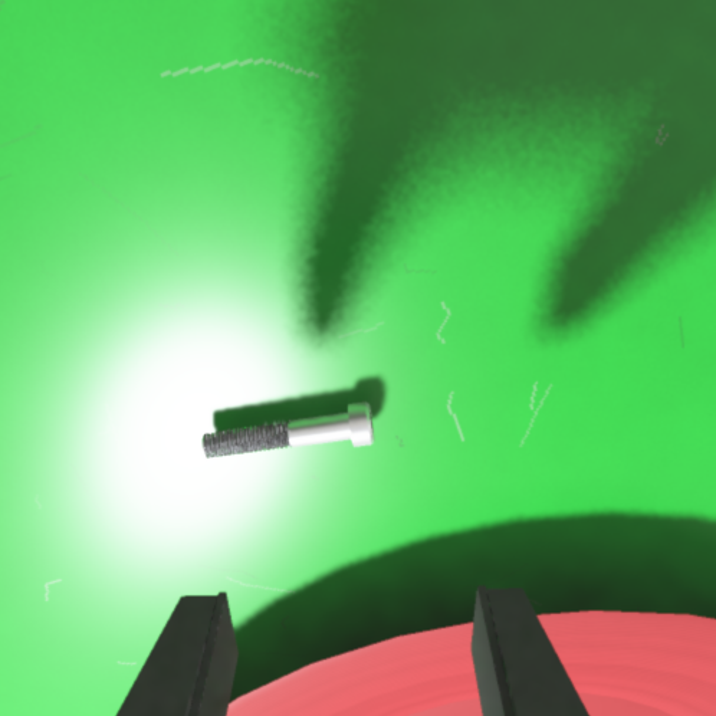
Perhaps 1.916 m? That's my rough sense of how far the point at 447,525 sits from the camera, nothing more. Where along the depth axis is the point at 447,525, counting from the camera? ~0.152 m
